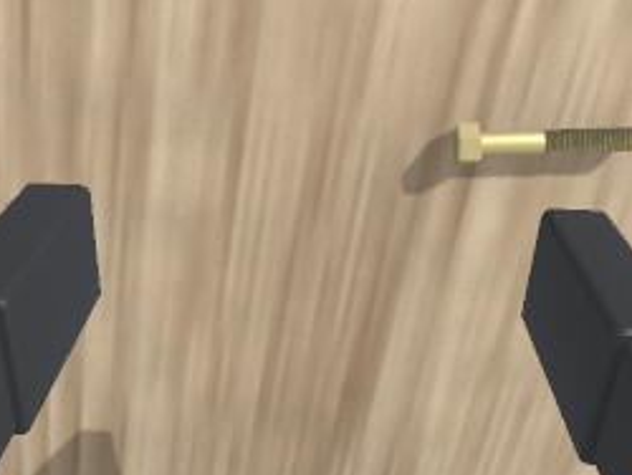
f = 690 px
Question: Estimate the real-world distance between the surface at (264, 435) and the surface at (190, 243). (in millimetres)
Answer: Just about 67mm.

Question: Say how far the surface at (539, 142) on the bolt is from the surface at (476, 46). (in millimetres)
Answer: About 28mm apart.

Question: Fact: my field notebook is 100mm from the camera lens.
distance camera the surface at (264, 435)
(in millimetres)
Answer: Approximately 217mm.

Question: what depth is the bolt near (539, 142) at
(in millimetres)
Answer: 164mm from the camera.

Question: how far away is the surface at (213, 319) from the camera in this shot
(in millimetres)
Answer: Roughly 199mm.

